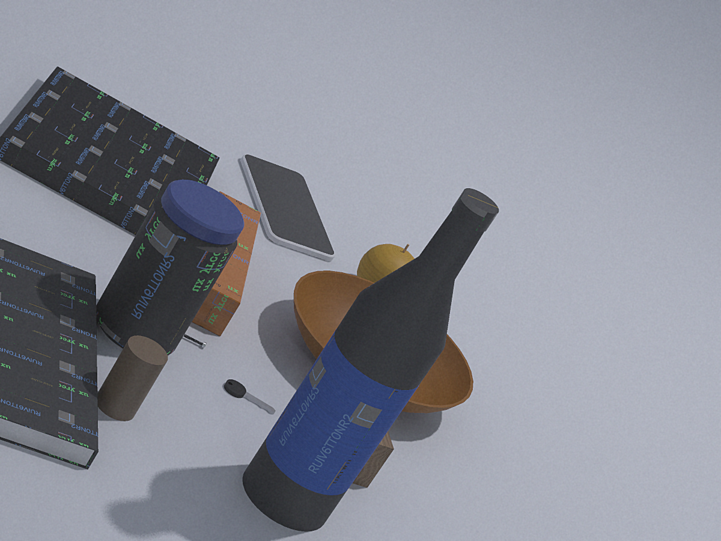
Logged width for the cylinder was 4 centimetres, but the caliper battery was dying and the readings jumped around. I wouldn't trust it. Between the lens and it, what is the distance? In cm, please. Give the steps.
Actual size: about 3.3 cm
Edges: (112, 367), (149, 389)
Size in pixels = sqrt((149 - 112)^2 + (389 - 367)^2) = 43 px
Focal length: about 1750 px
Depth = focal length * actual size / size in pixels = 1750 * 3.3 / 43 = 134.3 cm
